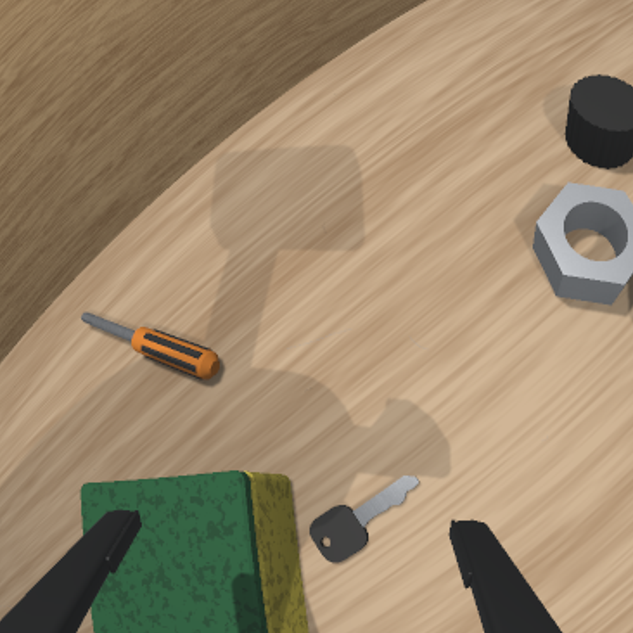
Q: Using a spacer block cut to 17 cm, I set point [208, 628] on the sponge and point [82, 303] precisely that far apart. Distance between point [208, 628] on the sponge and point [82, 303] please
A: 17 cm
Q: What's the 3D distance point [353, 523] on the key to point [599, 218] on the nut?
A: 13.3 cm
